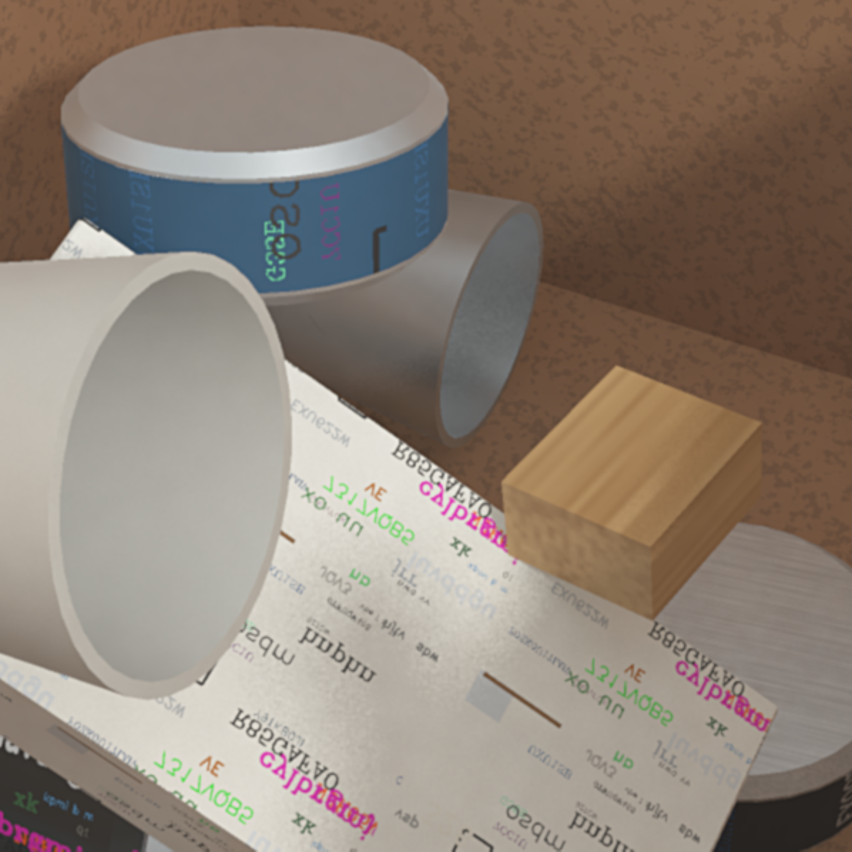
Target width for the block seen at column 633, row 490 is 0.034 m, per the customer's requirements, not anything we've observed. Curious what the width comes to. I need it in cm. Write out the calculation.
Distance ≈ 46.9 cm
Endpoints: (538, 444), (729, 532)
Size in pixels = √((729 - 538)² + (532 - 444)²) = 210 px
Focal length ≈ 2260 px
Real size = distance · size in pixels / focal length = 46.9 · 210 / 2260 = 4.4 cm
